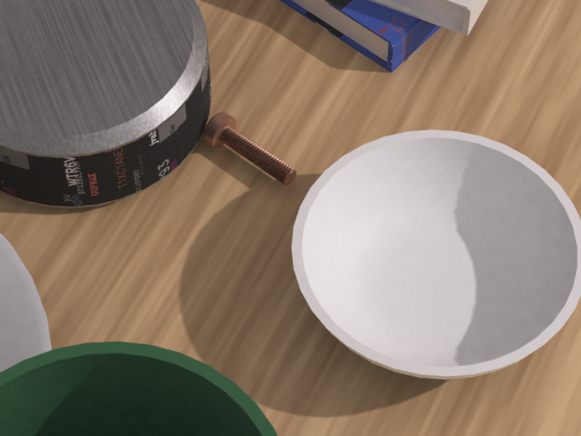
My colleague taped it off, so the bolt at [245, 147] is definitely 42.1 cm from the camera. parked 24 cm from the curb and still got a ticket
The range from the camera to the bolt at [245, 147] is 42.1 cm.
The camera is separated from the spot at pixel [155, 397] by 30.5 cm.
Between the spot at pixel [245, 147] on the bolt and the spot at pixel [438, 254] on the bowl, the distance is 5.5 cm.
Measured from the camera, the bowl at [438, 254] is 40.6 cm away.
